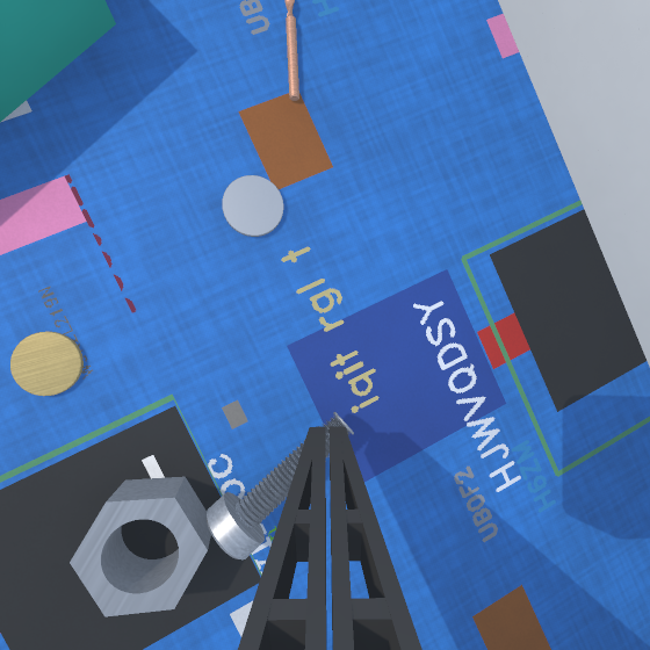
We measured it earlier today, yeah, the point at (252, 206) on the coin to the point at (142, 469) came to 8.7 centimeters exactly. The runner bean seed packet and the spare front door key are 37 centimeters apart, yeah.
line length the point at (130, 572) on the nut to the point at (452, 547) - 10.1 centimeters
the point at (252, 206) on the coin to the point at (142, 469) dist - 8.7 centimeters
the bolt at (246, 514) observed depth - 11.3 centimeters
